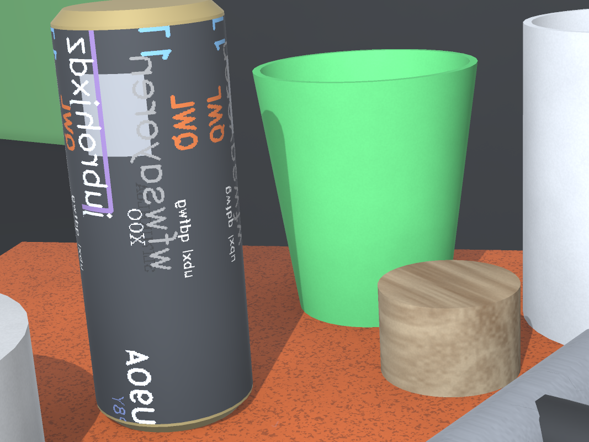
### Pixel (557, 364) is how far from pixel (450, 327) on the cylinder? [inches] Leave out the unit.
1.8

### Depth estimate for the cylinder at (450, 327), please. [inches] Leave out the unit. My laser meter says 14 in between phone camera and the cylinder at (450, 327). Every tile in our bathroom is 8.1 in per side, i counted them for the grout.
14

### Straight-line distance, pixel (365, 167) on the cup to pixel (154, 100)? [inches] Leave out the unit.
4.3

